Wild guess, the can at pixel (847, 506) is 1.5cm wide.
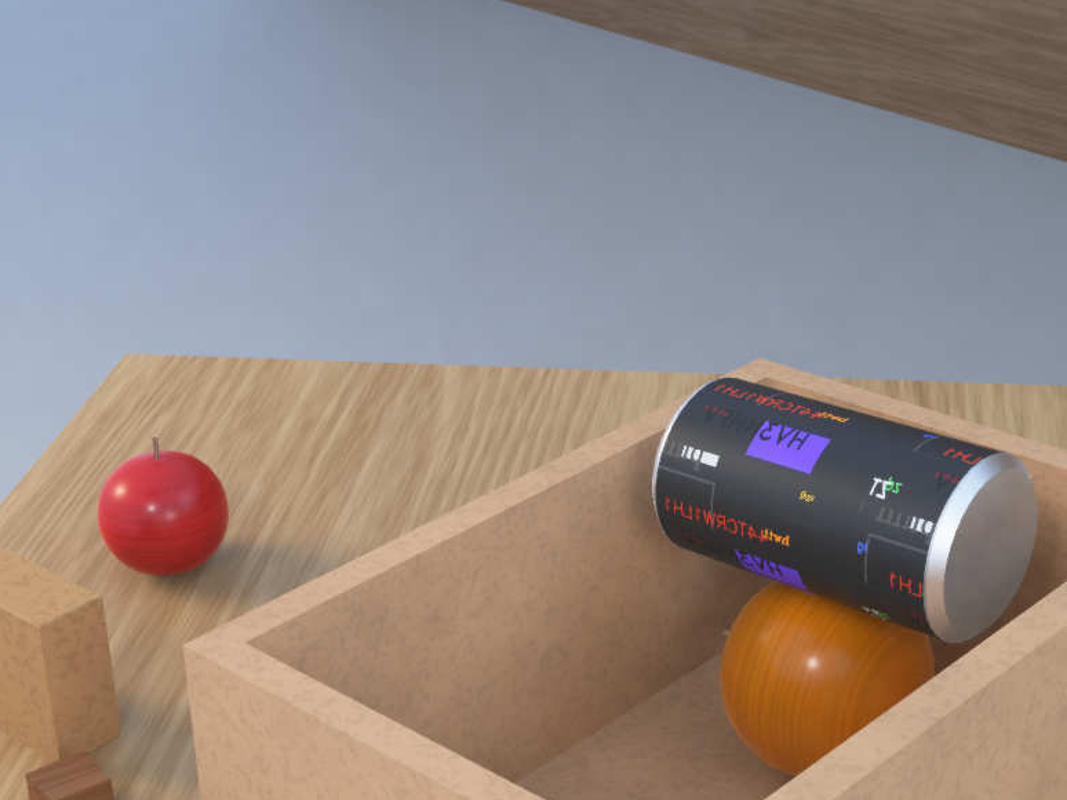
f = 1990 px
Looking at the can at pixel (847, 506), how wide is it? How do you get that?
Depth ≈ 68.3 cm
Edge pixels: (814, 593), (873, 416)
Size in pixels = sqrt((873 - 814)^2 + (593 - 416)^2) = 187 px
Real size = depth * size in pixels / focal length = 68.3 * 187 / 1990 = 6.4 cm
